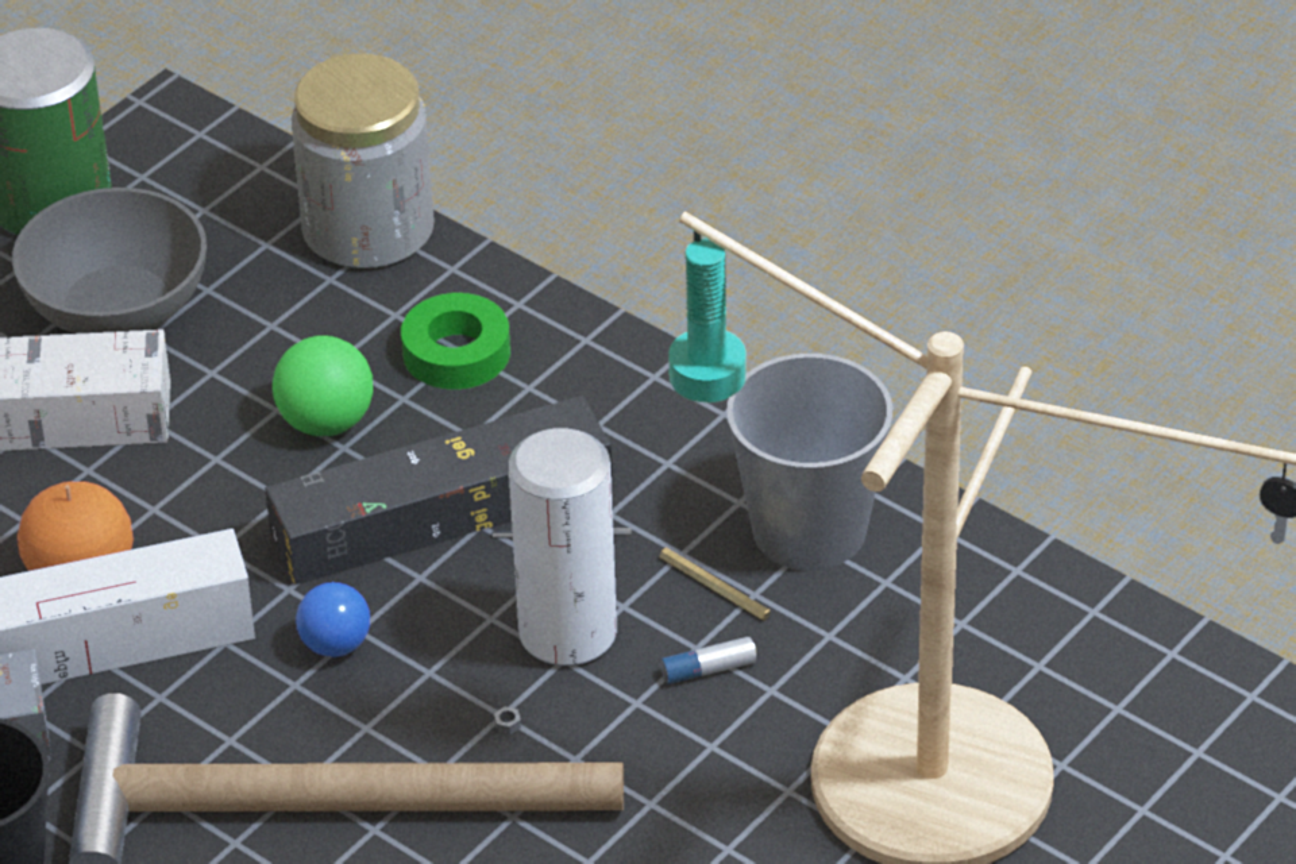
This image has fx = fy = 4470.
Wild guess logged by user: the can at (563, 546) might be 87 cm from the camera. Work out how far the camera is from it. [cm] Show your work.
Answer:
Actual size ≈ 5.1 cm
Edge pixels: (514, 549), (611, 544)
Apparent size = √((611 − 514)² + (549 − 544)²) = 97 px
Distance = focal length × actual size ÷ apparent size = 4470 × 5.1 ÷ 97 = 235.0 cm
